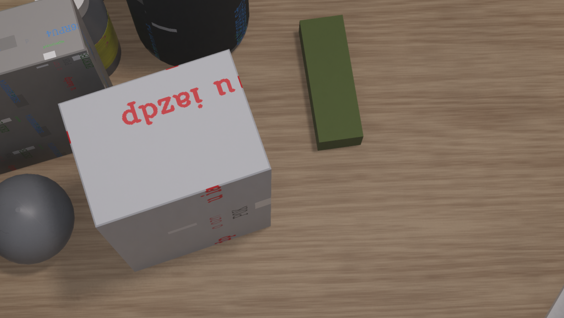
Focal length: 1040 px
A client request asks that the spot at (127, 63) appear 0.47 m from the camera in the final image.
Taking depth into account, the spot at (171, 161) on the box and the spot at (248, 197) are 0.063 m apart.
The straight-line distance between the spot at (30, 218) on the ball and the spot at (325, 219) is 0.189 m.
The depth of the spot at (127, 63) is 0.706 m.
